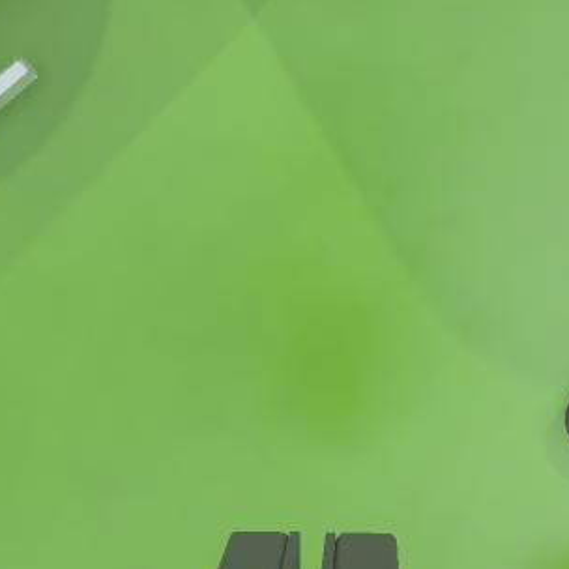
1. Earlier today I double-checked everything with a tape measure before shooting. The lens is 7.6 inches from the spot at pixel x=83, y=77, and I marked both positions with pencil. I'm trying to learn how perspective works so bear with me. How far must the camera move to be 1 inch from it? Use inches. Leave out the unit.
6.6
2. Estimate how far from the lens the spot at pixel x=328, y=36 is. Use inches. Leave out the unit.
7.3
